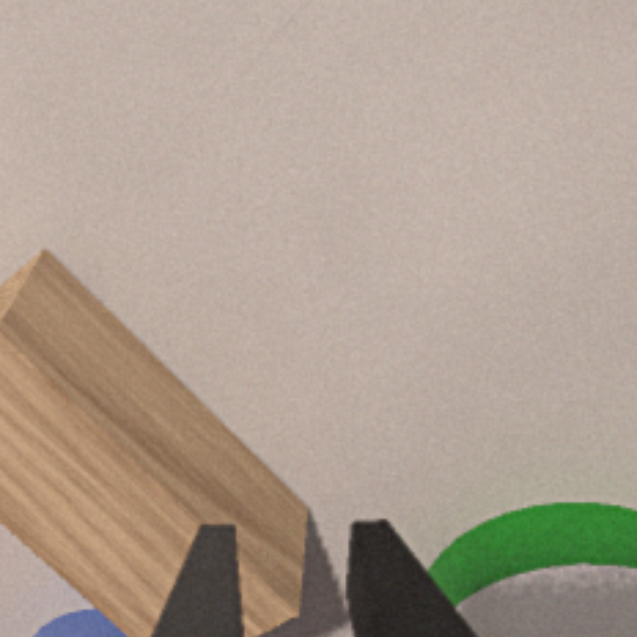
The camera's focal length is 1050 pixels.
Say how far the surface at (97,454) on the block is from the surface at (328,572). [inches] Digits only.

2.5

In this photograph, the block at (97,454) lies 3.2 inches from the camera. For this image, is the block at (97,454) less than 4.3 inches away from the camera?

Yes.

